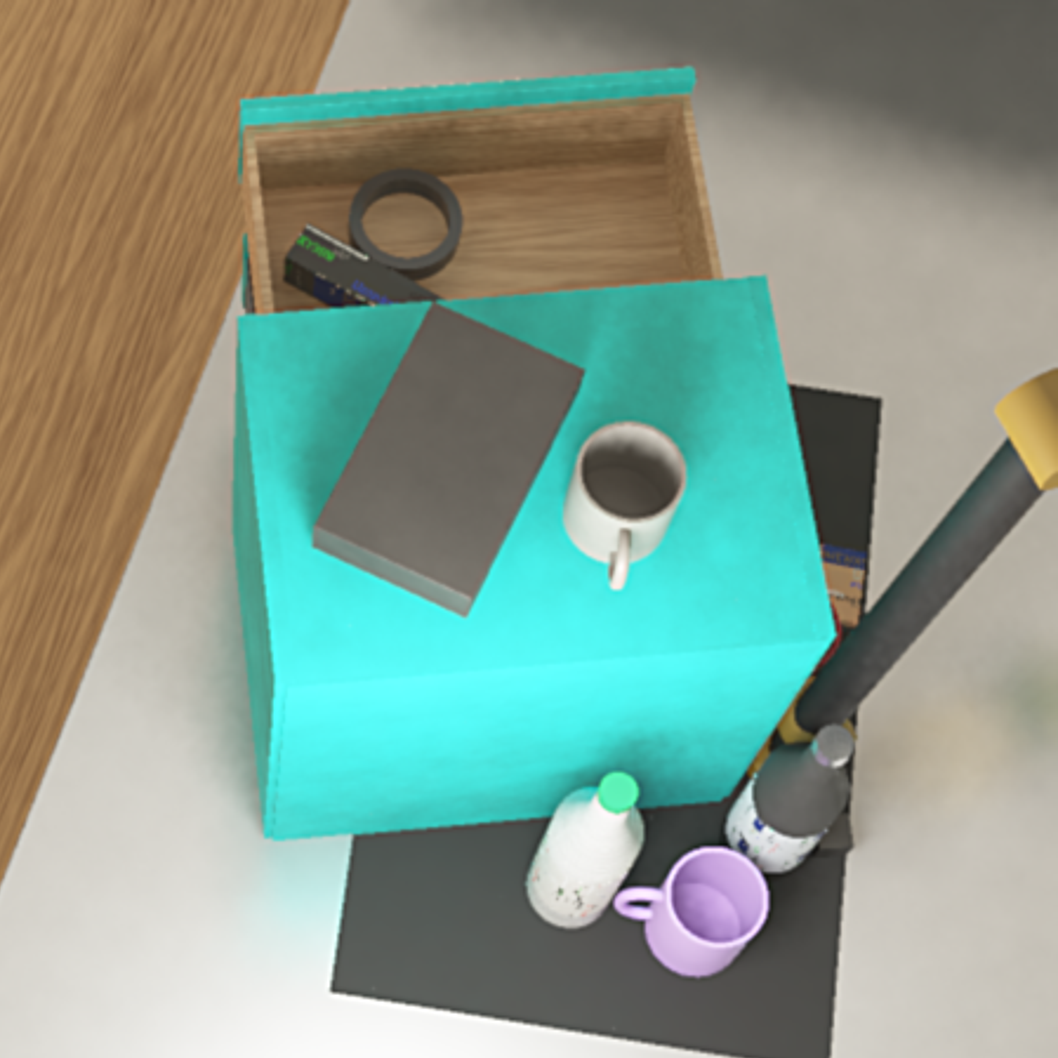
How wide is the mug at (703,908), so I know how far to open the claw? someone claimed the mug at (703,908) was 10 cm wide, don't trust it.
approx. 12 cm
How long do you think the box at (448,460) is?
approx. 22 cm
